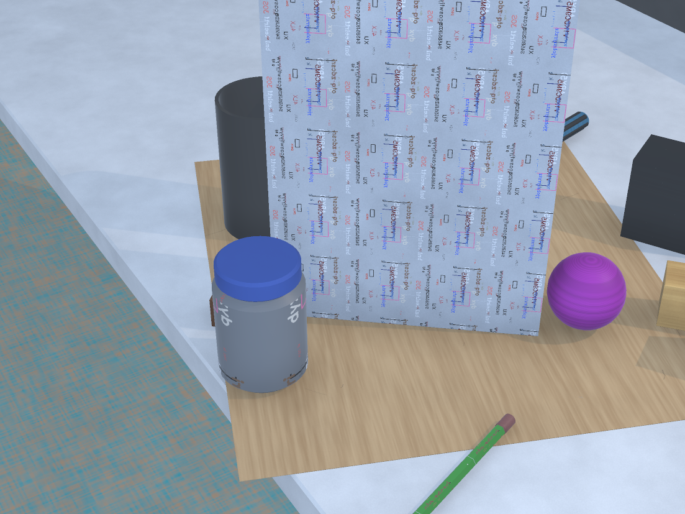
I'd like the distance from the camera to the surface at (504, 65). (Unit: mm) 688
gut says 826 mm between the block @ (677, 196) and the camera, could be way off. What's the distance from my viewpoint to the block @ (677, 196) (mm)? 867
